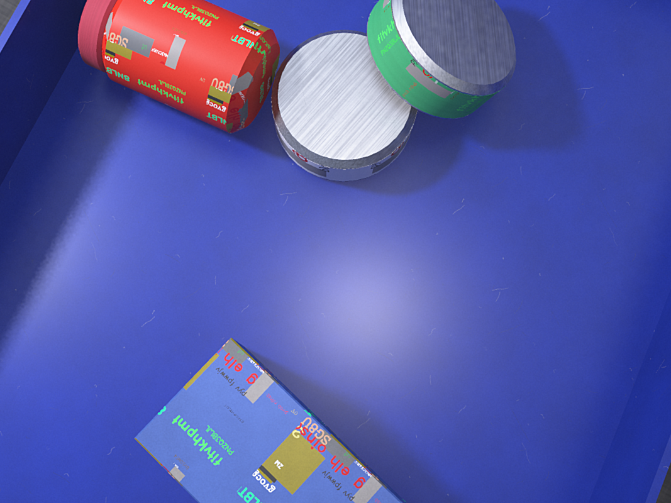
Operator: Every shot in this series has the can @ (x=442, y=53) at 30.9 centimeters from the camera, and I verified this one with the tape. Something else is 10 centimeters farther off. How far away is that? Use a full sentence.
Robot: That comes to 40.9 centimeters.
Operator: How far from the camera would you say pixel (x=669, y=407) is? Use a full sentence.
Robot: The scene depth at pixel (x=669, y=407) is 29.1 centimeters.
